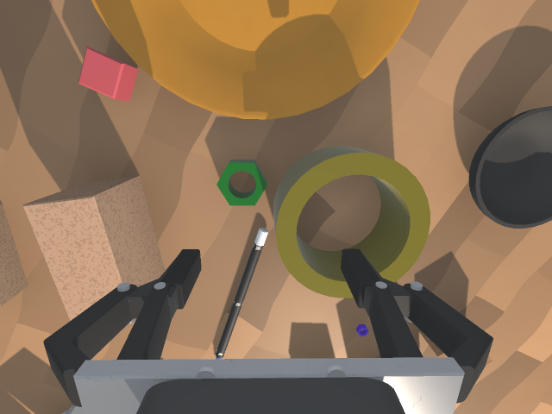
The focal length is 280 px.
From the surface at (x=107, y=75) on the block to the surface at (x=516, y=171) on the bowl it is 306 mm.
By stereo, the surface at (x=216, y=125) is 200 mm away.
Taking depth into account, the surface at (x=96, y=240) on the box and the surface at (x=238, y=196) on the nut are 91 mm apart.
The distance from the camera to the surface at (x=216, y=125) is 200 mm.
